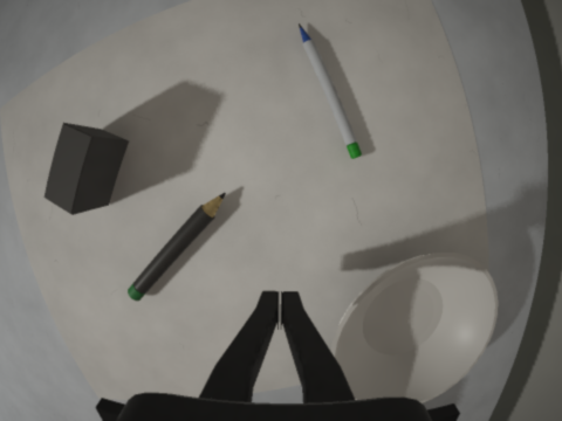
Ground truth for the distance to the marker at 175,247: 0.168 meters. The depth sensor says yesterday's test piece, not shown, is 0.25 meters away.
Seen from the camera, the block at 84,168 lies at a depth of 0.132 meters.
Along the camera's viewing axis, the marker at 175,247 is 0.168 meters out.
